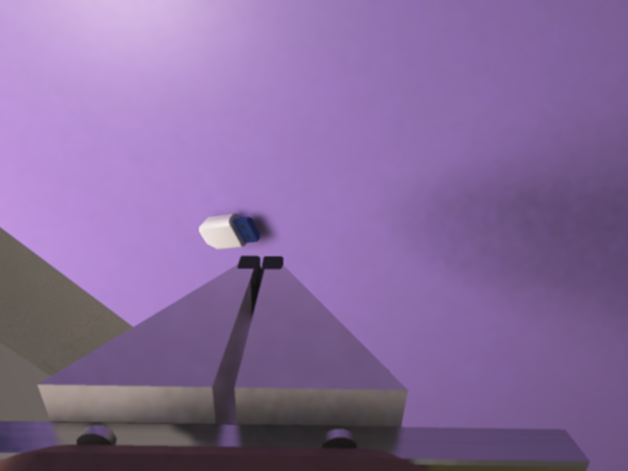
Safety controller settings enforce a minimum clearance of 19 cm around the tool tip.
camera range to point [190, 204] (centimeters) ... 18.6
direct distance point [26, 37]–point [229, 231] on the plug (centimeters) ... 12.5
